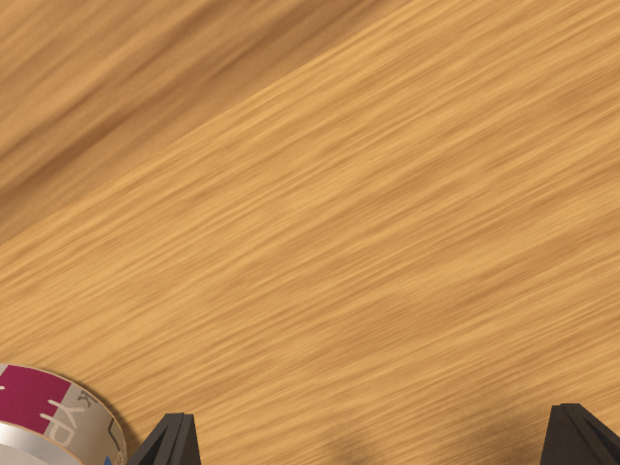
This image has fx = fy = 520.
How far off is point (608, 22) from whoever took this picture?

0.152 m

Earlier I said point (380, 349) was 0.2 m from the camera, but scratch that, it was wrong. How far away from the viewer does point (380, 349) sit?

0.199 m

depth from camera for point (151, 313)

0.189 m

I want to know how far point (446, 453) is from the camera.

0.225 m

